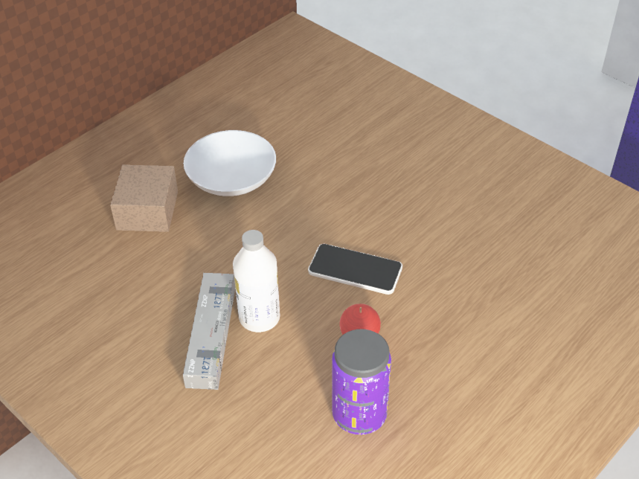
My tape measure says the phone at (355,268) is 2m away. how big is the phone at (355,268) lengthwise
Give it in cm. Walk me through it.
Depth = 200.0 cm (your figure)
Opposite edges: (313, 258), (398, 279)
Size in the image = sqrt((398 - 313)^2 + (279 - 258)^2) = 88 px
Focal length: about 940 px
True size = depth * size in the image / focal length = 200.0 * 88 / 940 = 18.7 cm
